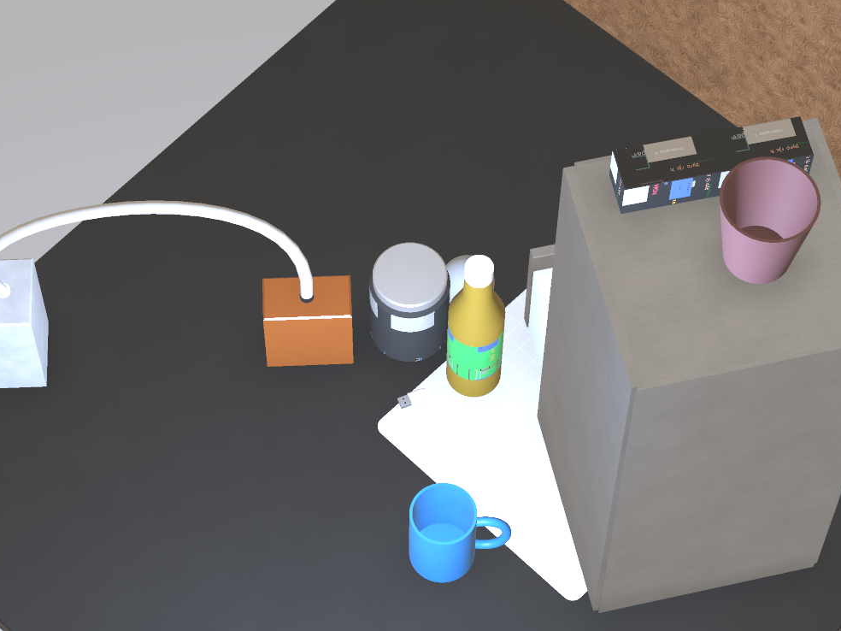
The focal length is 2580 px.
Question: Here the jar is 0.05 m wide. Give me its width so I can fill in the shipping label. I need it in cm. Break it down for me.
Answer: True size = 5.0 cm (from the question)
So the width is 5.0 cm.
